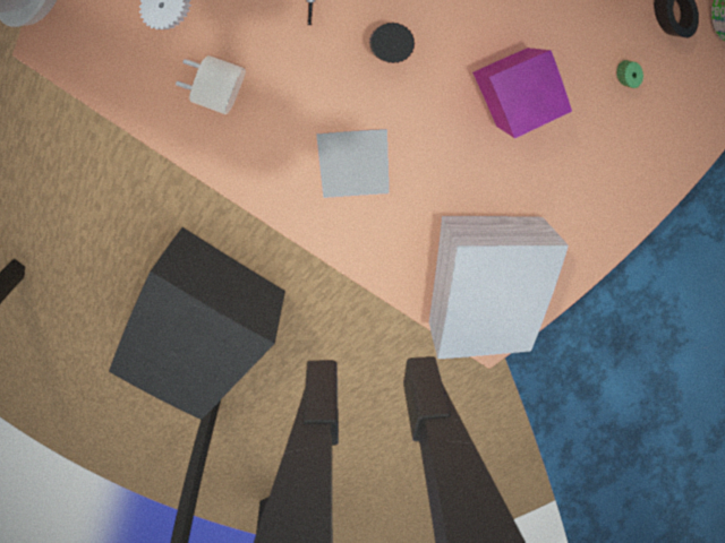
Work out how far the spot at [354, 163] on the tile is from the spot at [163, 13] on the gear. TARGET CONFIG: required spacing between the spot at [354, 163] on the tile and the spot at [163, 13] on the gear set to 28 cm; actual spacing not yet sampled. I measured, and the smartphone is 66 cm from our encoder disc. About 20 cm
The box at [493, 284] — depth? About 31 cm
